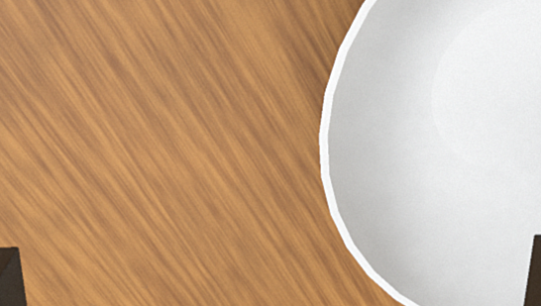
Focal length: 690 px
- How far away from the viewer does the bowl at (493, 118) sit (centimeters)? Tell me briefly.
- 31.8 centimeters.
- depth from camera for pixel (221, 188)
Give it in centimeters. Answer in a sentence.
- The camera is 32.8 centimeters from pixel (221, 188).
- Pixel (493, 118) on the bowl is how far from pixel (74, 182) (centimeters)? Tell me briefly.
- Somewhere around 19.6 centimeters.
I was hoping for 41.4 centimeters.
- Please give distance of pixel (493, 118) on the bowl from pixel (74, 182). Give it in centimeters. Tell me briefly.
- 19.6 centimeters
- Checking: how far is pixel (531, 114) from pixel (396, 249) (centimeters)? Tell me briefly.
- Somewhere around 8.7 centimeters.
